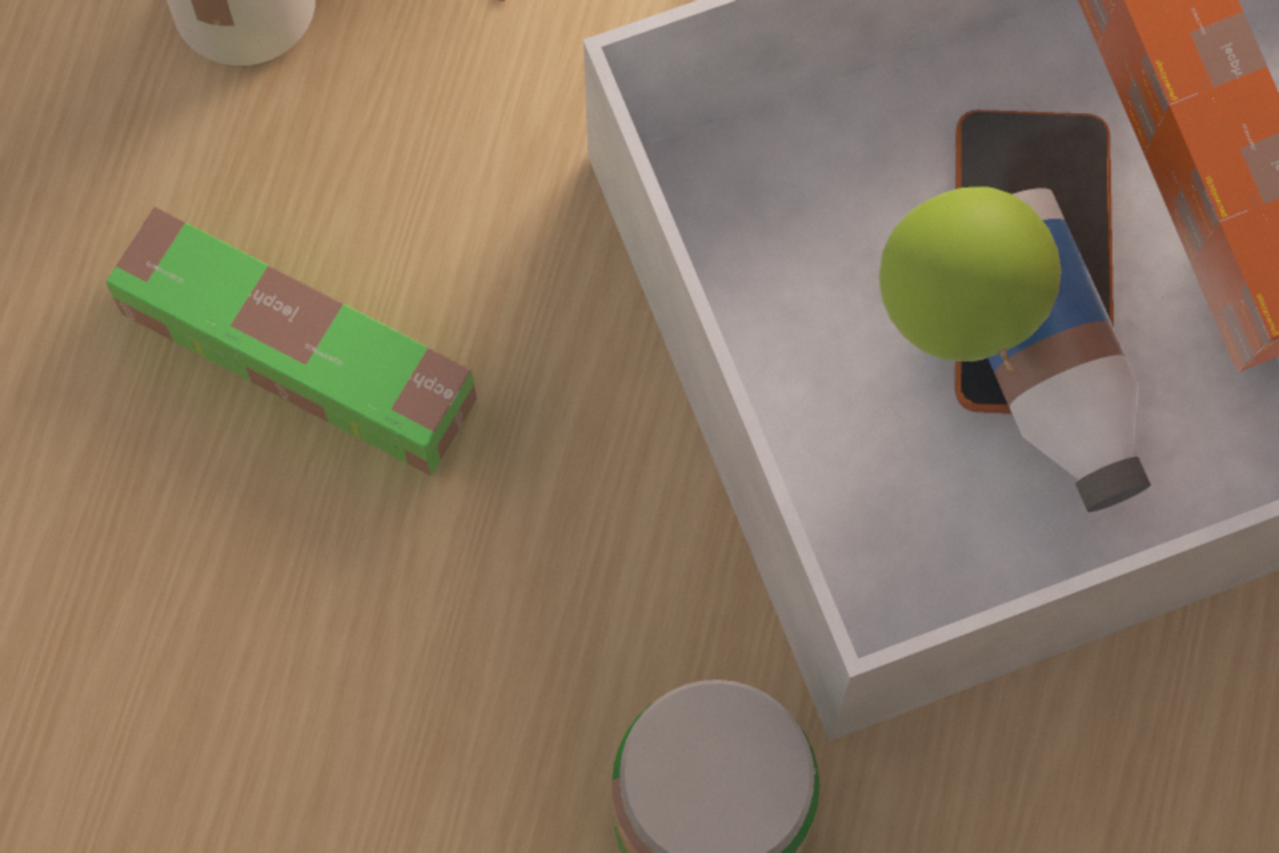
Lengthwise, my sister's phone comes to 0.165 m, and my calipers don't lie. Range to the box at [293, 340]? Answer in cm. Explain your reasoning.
Physical size ≈ 17.0 cm
Edge pixels: (125, 252), (459, 427)
Apparent size = √((459 - 125)² + (427 - 252)²) = 377 px
Focal length ≈ 2660 px
Depth = focal length × physical size / apparent size = 2660 × 17.0 / 377 = 119.9 cm
